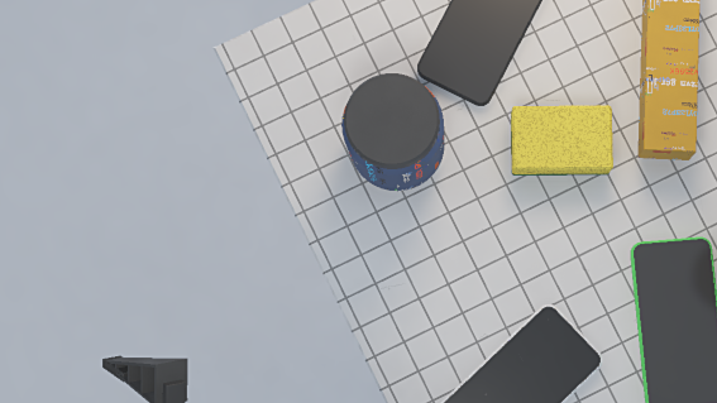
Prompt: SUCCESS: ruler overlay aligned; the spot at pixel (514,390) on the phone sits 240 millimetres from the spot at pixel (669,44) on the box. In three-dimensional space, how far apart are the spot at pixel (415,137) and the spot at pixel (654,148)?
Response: 155 millimetres

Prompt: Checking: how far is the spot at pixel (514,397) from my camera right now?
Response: 760 millimetres

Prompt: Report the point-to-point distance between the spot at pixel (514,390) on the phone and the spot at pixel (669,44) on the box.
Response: 240 millimetres

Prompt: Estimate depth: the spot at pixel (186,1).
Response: 1492 millimetres

